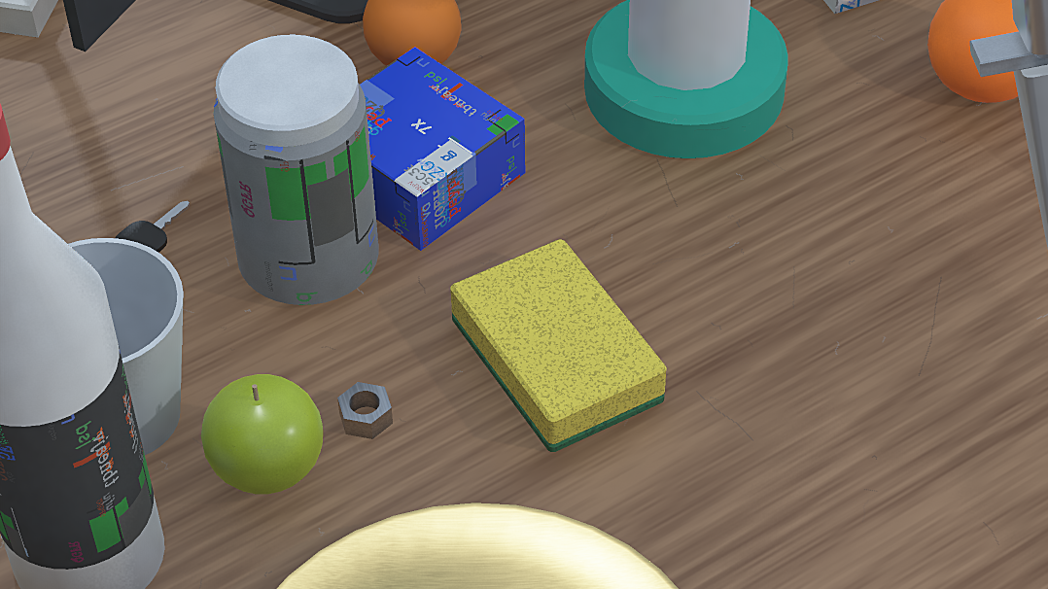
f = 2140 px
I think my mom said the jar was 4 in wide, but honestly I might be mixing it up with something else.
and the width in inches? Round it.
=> approx. 3 in
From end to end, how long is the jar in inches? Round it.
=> approx. 6 in
